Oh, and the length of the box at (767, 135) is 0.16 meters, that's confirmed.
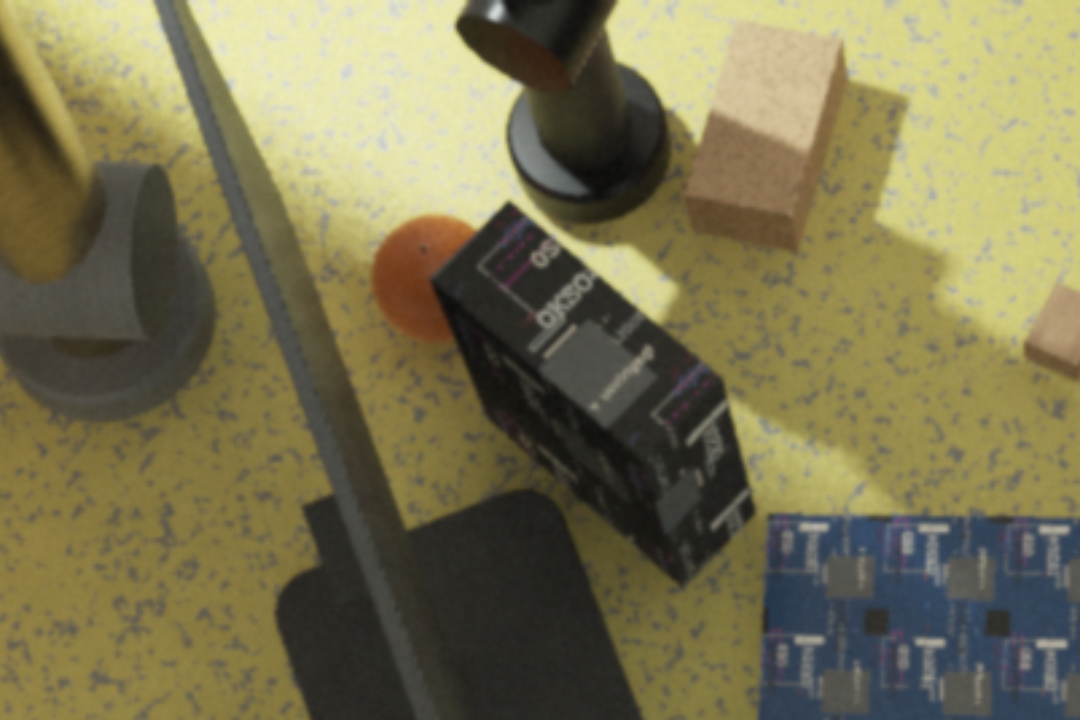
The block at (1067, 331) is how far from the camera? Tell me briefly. 2.68 meters.
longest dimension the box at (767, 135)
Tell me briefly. 0.16 meters.
